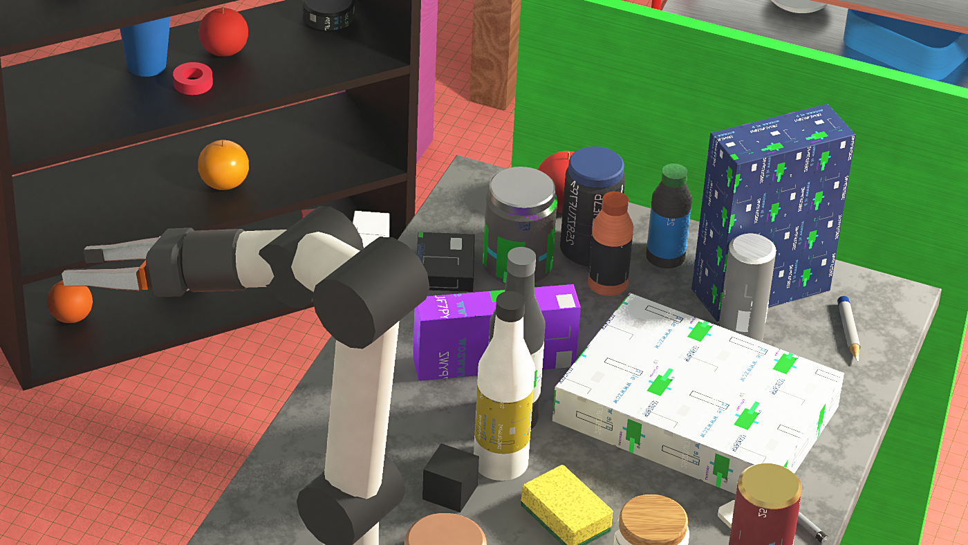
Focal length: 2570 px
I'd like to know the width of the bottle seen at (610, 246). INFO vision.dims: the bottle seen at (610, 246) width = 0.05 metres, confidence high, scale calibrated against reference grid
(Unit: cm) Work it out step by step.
Physical size ≈ 5.0 cm (your figure)
So the width is 5.0 cm.
